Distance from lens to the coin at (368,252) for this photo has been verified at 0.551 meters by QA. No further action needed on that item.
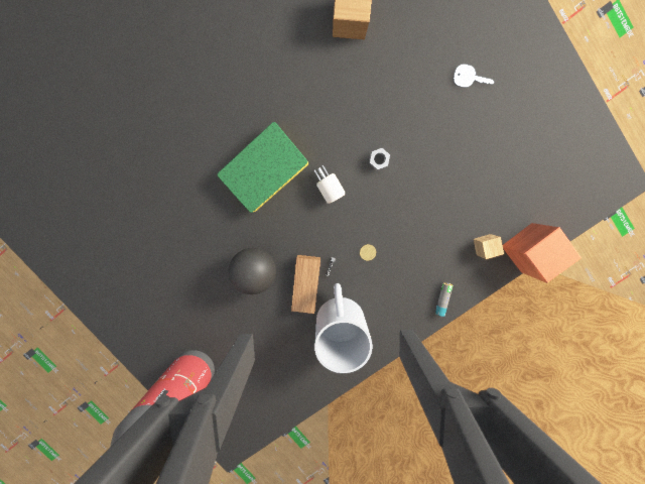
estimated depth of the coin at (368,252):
0.551 meters
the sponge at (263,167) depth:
0.496 meters
